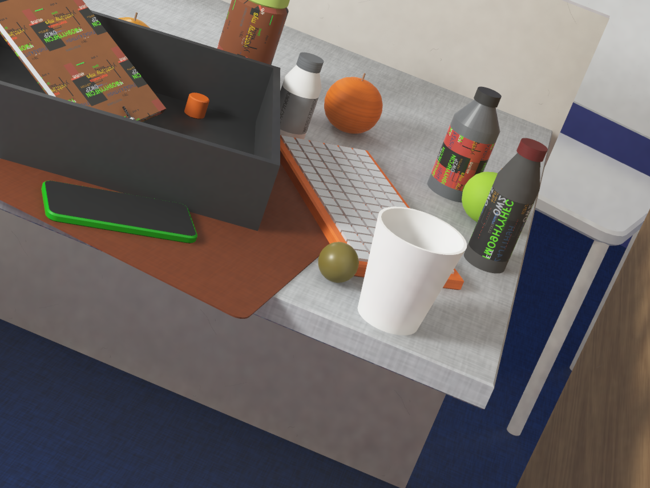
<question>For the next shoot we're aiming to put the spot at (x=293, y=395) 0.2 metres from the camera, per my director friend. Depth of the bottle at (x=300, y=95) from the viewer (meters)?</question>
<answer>1.53</answer>
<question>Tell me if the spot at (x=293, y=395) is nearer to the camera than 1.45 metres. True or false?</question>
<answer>False.</answer>
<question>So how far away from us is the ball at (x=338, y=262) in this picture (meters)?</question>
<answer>1.25</answer>
